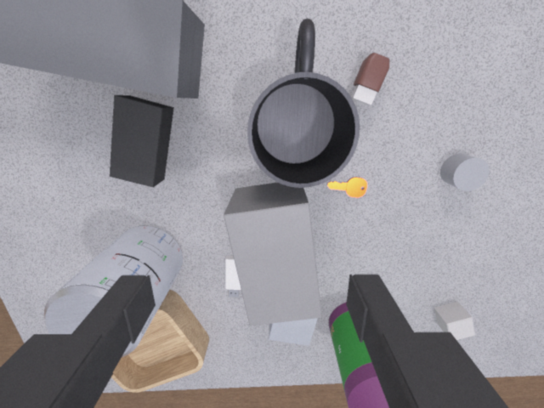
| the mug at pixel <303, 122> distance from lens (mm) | 255 |
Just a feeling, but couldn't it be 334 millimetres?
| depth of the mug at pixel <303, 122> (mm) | 255 |
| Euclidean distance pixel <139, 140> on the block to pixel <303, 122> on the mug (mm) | 147 |
